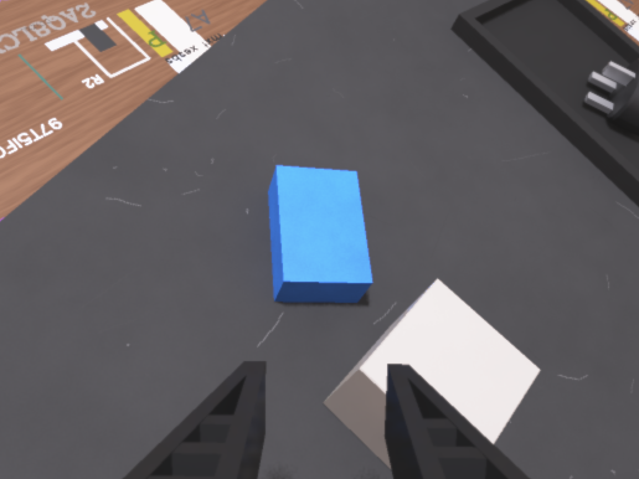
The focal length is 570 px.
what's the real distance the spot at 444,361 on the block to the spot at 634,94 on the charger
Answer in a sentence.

Measured in 3D, the distance from the spot at 444,361 on the block to the spot at 634,94 on the charger is 243 millimeters.

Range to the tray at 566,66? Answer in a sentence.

The camera depth at the tray at 566,66 is 392 millimeters.

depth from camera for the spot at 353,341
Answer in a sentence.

The camera is separated from the spot at 353,341 by 258 millimeters.

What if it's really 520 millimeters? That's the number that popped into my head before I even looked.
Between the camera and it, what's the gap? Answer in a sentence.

The spot at 353,341 is at a depth of 258 millimeters.

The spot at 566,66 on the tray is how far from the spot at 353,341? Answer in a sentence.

Going straight from the spot at 566,66 on the tray to the spot at 353,341 covers 263 millimeters.

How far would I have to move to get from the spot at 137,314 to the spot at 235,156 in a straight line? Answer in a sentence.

Taking depth into account, the spot at 137,314 and the spot at 235,156 are 95 millimeters apart.

